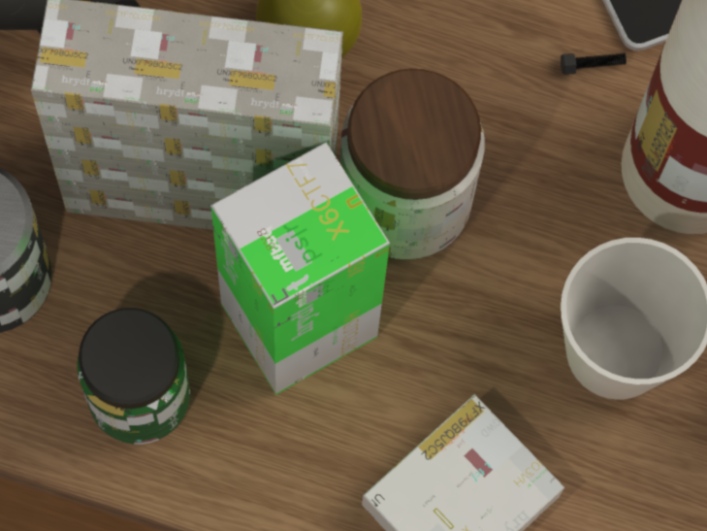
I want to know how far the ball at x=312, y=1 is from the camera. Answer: 134.7 cm or so.
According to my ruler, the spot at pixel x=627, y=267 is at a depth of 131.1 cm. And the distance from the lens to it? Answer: You said it's 131.1 cm.
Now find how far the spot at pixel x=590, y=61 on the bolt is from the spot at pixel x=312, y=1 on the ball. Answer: Straight line: 18.7 cm.
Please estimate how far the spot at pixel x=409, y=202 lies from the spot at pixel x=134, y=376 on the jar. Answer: 18.7 cm
